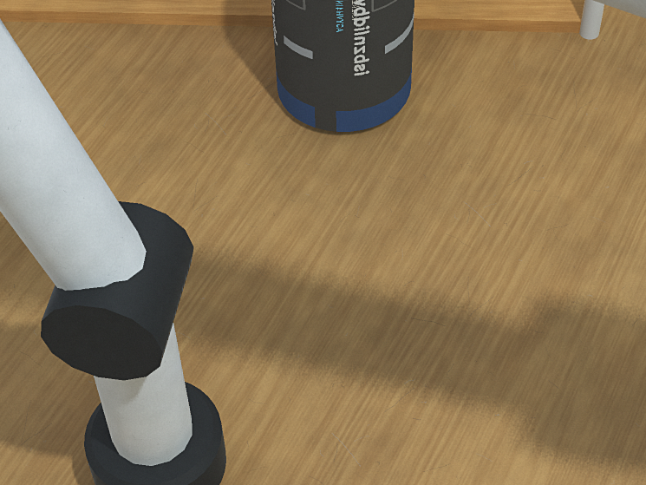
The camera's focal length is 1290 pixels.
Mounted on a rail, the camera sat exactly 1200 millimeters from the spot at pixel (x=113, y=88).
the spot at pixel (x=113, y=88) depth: 1200 millimeters.
